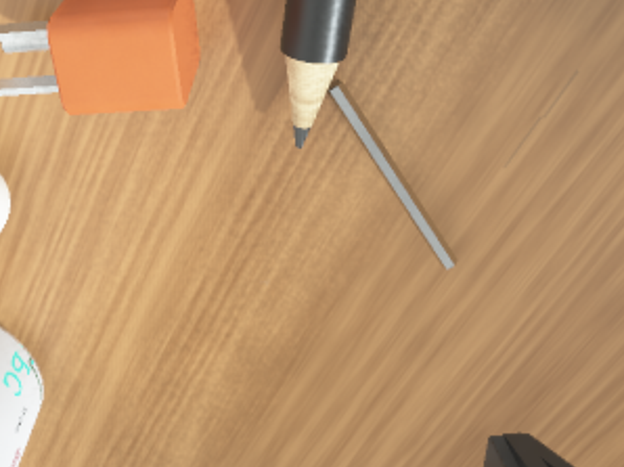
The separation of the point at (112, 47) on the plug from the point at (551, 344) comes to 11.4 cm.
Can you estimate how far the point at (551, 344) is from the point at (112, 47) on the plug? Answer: 11.4 cm
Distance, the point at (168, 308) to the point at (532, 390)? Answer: approx. 8.2 cm
